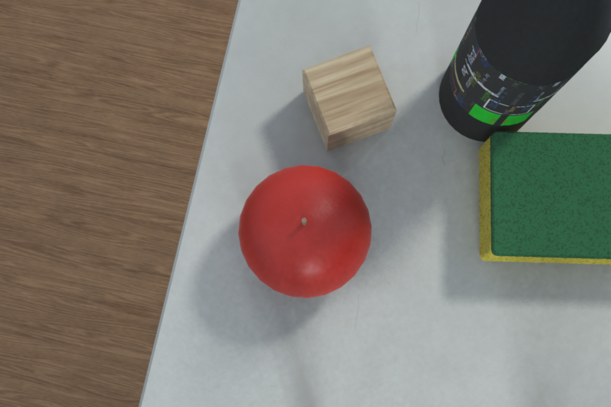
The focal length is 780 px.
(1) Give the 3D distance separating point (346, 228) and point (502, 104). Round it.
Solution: 11 centimetres.
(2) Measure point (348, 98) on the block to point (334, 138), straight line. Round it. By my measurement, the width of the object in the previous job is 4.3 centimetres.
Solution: 3 centimetres.
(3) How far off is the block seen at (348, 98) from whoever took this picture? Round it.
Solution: 46 centimetres.
